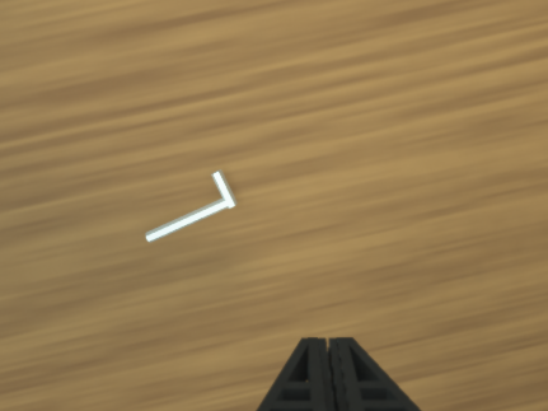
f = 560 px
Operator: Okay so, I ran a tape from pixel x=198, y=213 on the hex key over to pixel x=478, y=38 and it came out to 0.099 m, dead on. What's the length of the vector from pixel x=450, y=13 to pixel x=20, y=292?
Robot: Straight line: 0.156 m.
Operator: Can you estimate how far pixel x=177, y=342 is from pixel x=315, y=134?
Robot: I get 0.081 m.
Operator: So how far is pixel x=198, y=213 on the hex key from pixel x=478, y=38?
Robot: It comes to 0.099 m.
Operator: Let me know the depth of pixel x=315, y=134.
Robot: The depth is 0.17 m.
